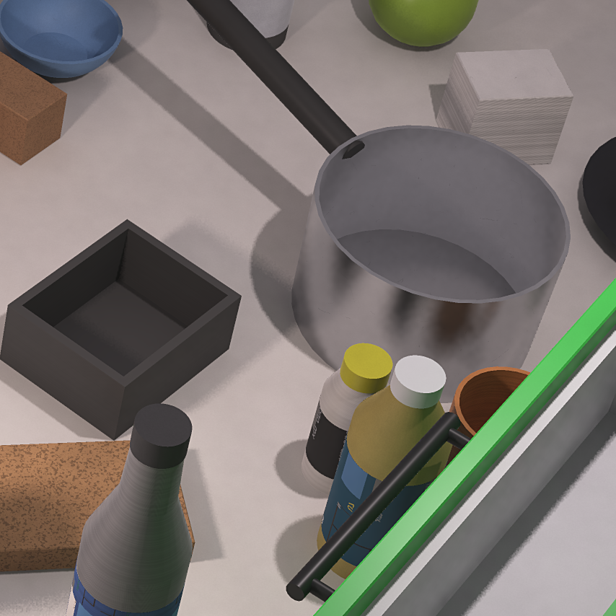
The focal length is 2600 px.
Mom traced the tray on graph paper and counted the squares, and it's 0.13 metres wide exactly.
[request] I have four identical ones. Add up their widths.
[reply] 0.52 metres
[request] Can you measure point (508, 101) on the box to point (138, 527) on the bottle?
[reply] about 0.6 metres
